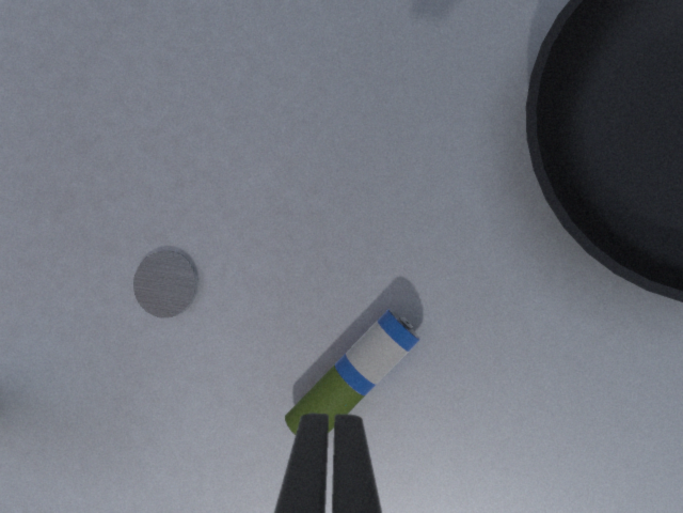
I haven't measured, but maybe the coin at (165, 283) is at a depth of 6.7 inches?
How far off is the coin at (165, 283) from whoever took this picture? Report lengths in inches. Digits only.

9

